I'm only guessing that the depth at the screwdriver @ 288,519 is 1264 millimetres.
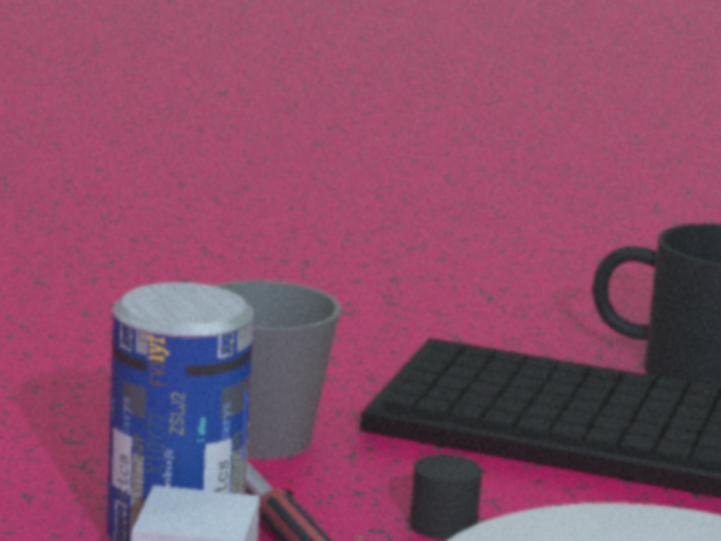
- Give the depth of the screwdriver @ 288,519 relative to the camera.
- Depth: 1051 millimetres.
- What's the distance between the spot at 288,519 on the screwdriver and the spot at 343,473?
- Somewhere around 101 millimetres.
